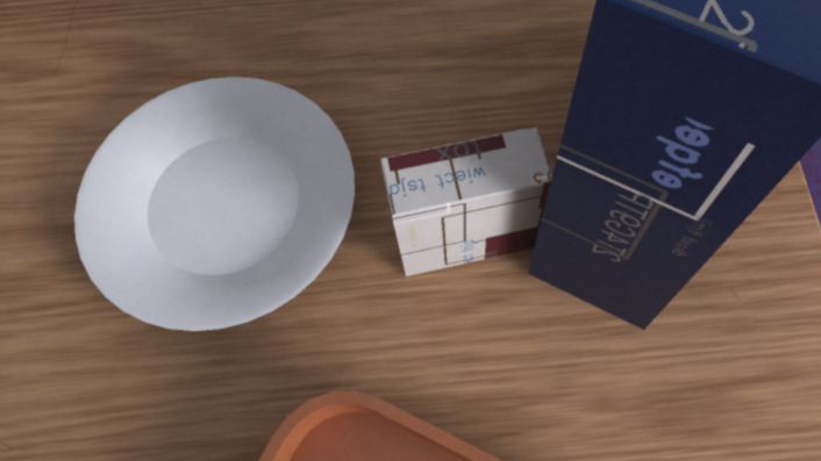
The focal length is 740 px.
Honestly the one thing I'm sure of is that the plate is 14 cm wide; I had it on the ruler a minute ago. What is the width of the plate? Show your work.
True span = 14.0 cm (as stated)
So the width is 14.0 cm.
